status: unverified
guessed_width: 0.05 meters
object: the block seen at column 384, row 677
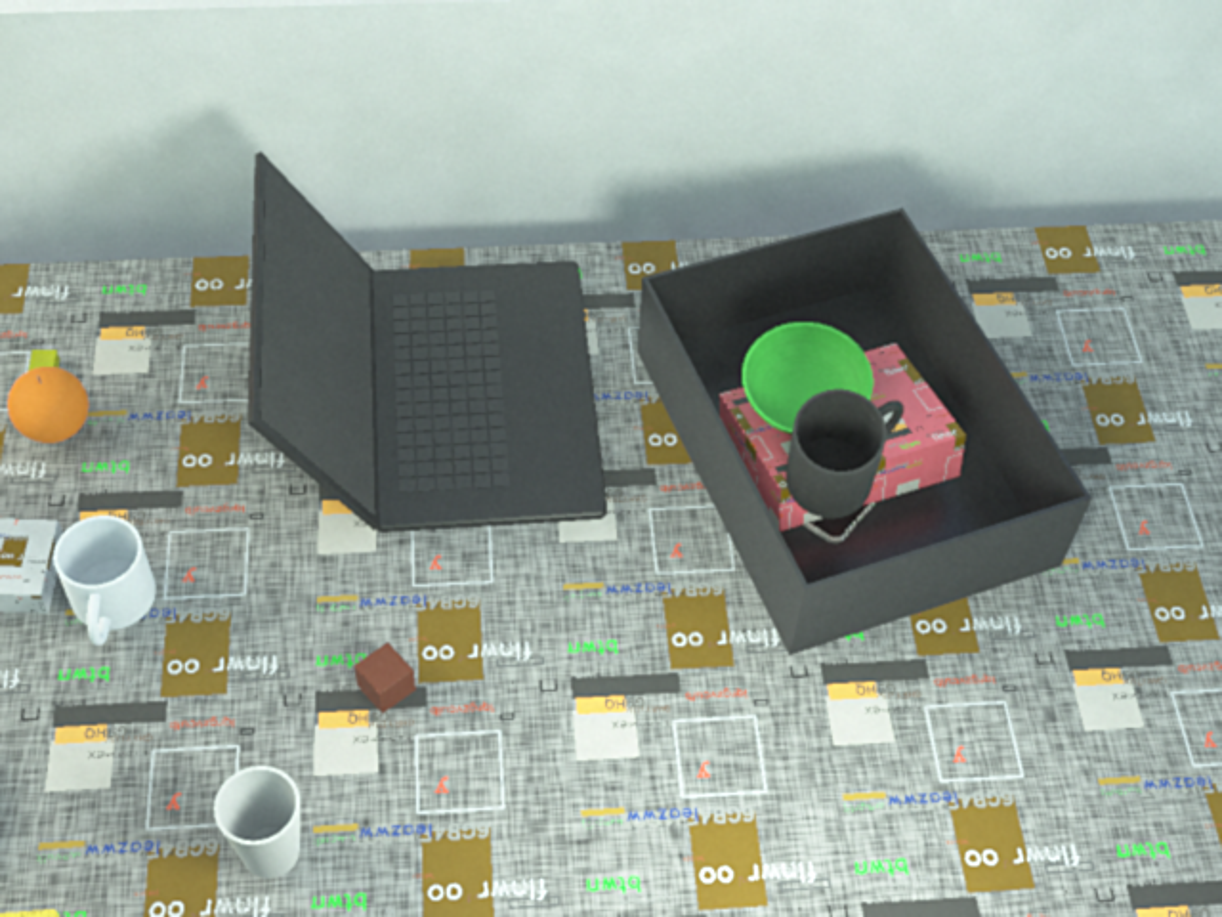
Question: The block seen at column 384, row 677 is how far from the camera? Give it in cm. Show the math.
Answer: True size ≈ 4.9 cm
Edge pixels: (363, 693), (406, 661)
Size in the image = √((406 - 363)² + (693 - 661)²) = 54 px
Focal length ≈ 1760 px
Depth = focal length × true size / size in the image = 1760 × 4.9 / 54 = 159.7 cm
